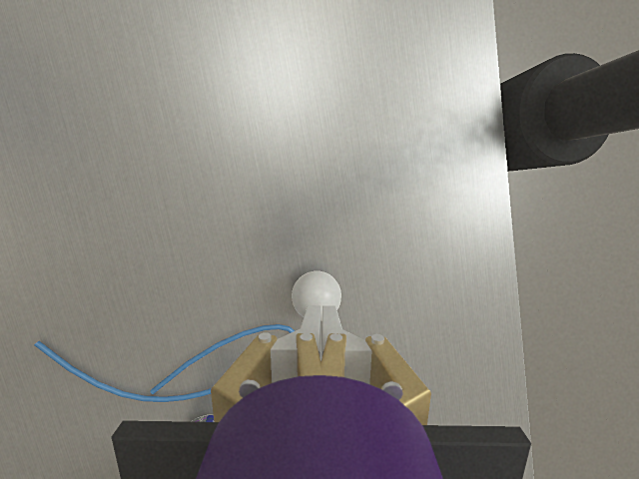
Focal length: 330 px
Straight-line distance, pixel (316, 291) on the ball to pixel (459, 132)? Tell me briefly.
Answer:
Around 18.4cm, point to point.
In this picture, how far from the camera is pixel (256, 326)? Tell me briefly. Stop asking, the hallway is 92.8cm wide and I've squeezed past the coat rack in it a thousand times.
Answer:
28cm from the camera.
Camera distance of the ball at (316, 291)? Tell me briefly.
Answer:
24.4cm from the camera.
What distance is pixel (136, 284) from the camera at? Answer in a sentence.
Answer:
It's roughly 26.3cm from the lens.
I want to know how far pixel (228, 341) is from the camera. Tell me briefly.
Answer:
Looks like 27.4cm.
